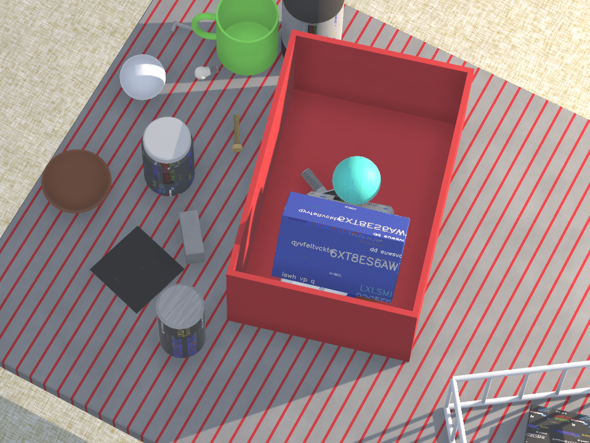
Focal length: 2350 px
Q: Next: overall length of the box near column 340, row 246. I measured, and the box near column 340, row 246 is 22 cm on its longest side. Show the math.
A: True span = 22.0 cm (as stated)
No estimate is needed, so the answer is 22.0 cm.
